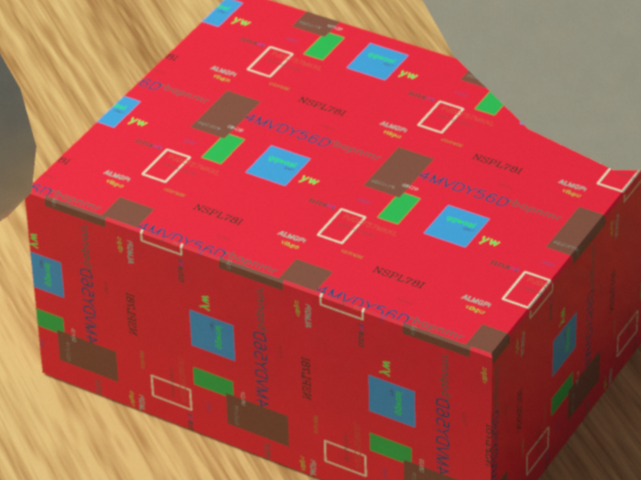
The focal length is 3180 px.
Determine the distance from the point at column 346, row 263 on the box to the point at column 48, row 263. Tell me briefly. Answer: Around 0.102 meters.
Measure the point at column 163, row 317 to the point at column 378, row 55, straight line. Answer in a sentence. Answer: It's about 0.117 meters.
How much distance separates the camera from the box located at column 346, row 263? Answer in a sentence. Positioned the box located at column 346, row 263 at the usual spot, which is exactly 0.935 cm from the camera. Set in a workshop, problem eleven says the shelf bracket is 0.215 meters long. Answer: I think there's been a mix-up: it looks like 0.935 meters, not 0.935 cm.
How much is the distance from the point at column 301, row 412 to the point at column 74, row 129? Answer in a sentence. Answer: I'd say 0.197 meters.
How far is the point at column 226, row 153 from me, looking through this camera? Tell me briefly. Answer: Close to 0.978 meters.
